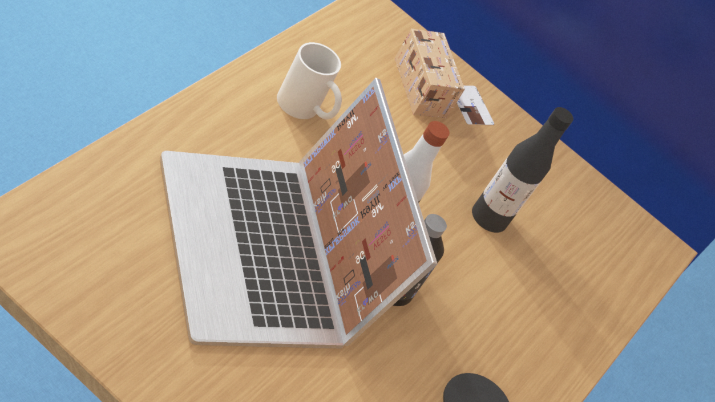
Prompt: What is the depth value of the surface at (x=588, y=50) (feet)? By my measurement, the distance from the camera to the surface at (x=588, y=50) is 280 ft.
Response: It looks closer to 6.9 ft, so I'd double-check that 280 ft.

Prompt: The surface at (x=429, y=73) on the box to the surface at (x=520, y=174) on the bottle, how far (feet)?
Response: 0.8 ft.

